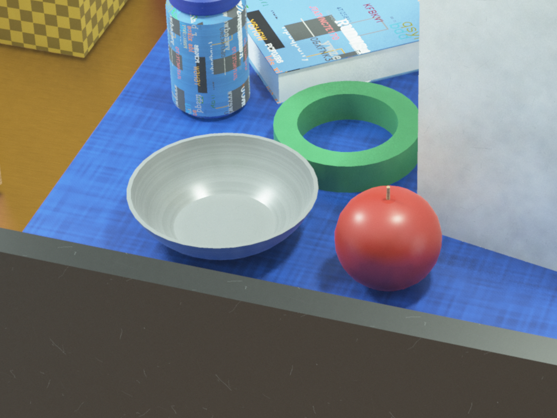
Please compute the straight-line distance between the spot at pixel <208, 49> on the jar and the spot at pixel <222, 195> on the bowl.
approx 0.117 m

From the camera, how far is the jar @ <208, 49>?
About 1.612 m from the camera.

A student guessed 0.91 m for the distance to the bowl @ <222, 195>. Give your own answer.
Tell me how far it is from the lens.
Approximately 1.572 m.

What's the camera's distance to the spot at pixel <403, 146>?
Its depth is about 1.579 m.

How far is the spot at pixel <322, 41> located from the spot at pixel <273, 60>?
They're about 0.047 m apart.

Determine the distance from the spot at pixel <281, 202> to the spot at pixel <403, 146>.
They're about 0.102 m apart.

